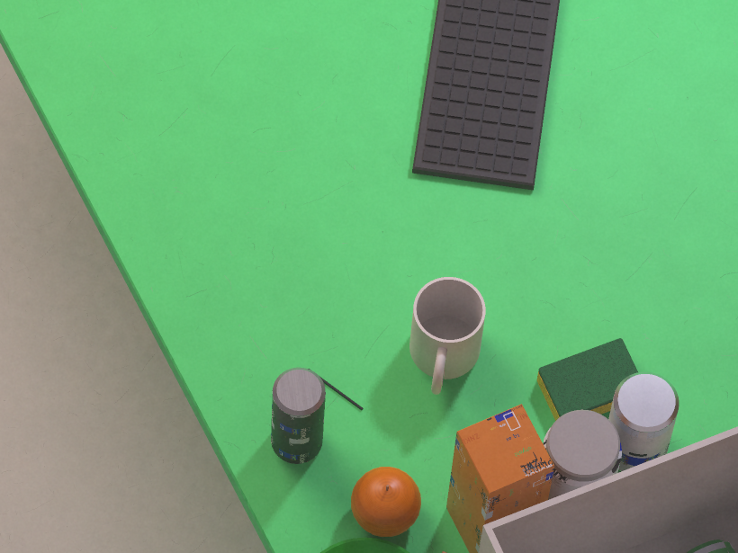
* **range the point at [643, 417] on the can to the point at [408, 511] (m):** 0.26
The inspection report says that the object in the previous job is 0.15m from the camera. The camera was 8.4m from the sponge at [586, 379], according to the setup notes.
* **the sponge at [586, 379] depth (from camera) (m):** 8.4
